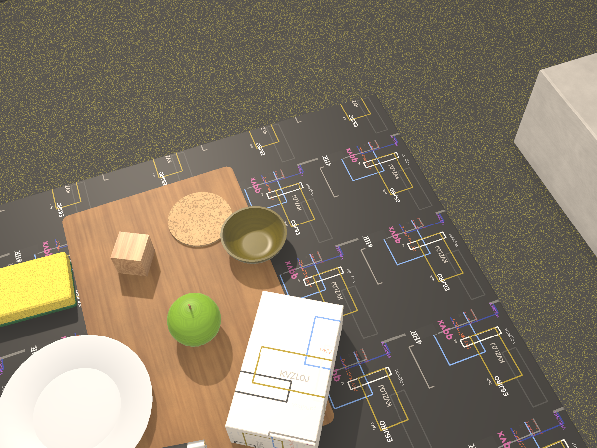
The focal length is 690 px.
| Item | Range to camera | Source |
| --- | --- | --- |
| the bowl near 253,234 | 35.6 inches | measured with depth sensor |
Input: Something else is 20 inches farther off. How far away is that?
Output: 55.6 inches.
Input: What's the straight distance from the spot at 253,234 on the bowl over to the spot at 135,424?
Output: Roughly 11 inches.
